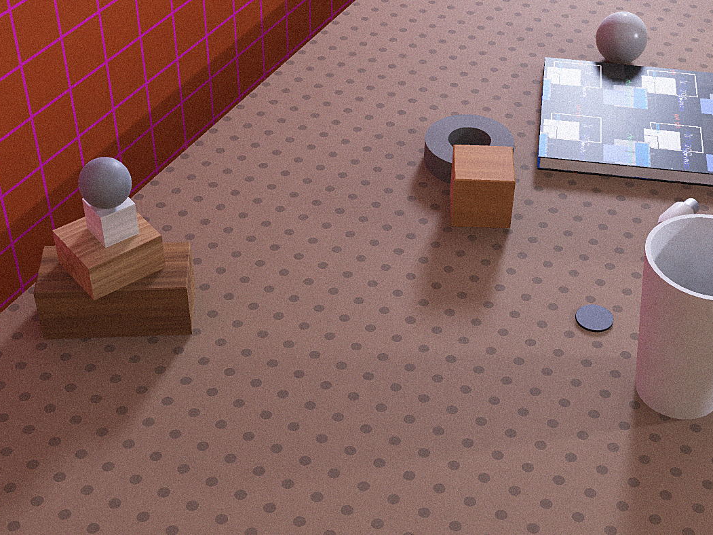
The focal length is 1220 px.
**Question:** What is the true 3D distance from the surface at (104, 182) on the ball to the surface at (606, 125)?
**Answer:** My estimate is 409 millimeters.

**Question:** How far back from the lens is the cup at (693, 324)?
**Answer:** 660 millimeters or so.

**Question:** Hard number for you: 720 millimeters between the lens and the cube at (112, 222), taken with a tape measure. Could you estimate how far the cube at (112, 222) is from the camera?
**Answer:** The depth is 720 millimeters.

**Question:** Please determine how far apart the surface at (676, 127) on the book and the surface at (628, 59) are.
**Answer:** Straight line: 99 millimeters.

